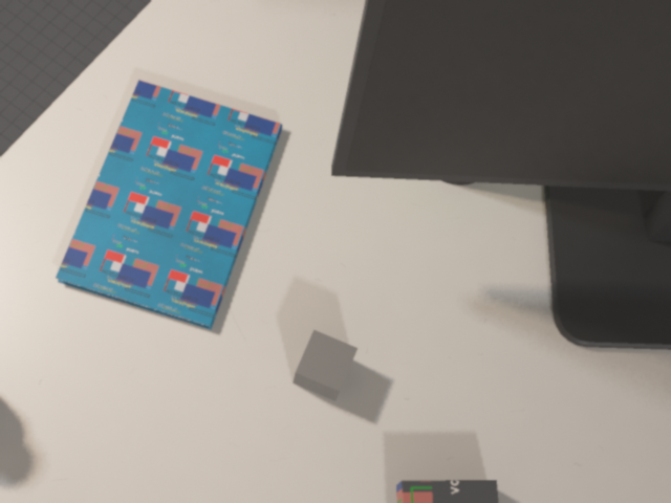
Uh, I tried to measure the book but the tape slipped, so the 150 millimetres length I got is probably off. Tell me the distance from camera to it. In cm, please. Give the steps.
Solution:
Physical size ≈ 18.5 cm
Opposite edges: (132, 305), (205, 100)
Size in the image = sqrt((205 - 132)^2 + (305 - 100)^2) = 218 px
Focal length ≈ 1010 px
Distance from the camera = focal length * physical size / size in the image = 1010 * 18.5 / 218 = 85.7 cm
